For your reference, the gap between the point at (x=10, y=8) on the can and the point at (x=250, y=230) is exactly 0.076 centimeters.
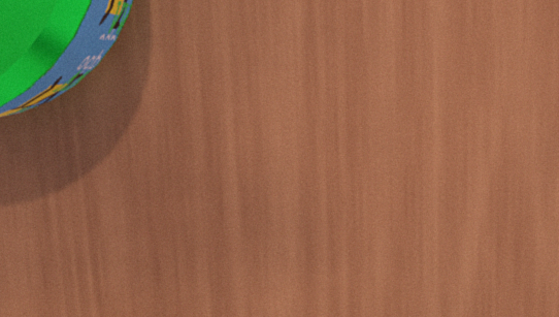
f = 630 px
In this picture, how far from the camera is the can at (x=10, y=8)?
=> 12.6 centimeters
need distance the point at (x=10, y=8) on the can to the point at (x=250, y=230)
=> About 7.6 centimeters, going by the photo. Is 0.076 centimeters a typo?
